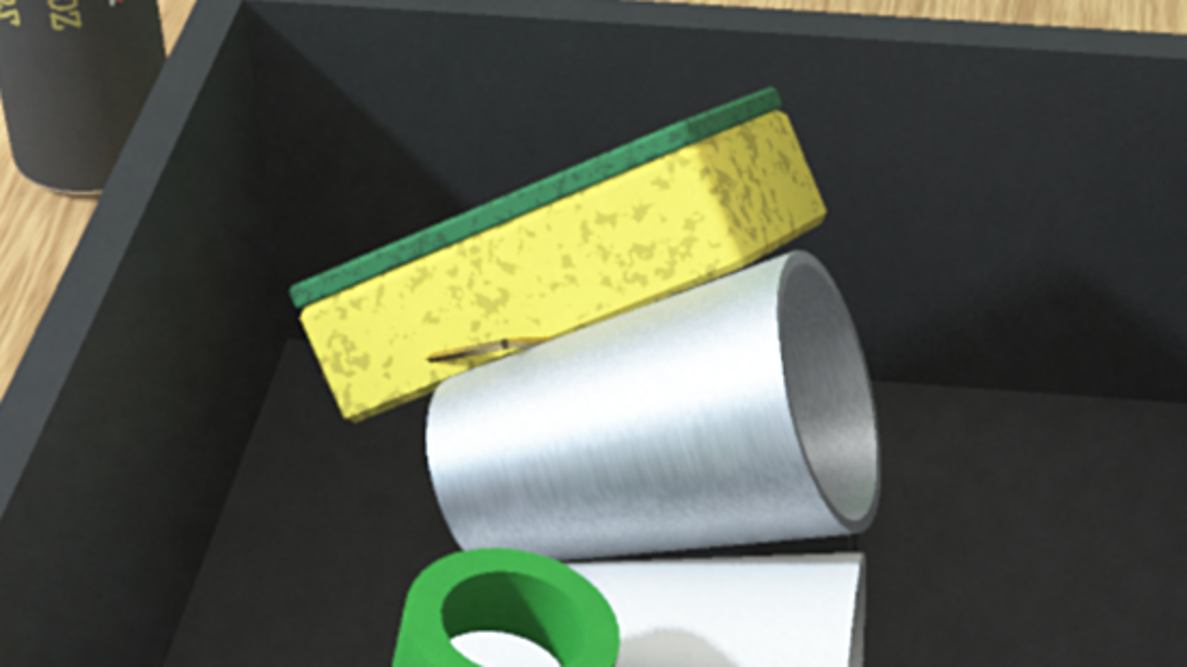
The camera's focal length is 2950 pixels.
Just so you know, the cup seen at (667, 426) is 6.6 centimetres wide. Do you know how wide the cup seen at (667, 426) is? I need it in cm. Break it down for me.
Physical size: about 6.6 cm (your figure)
No estimate is needed, so the answer is 6.6 cm.
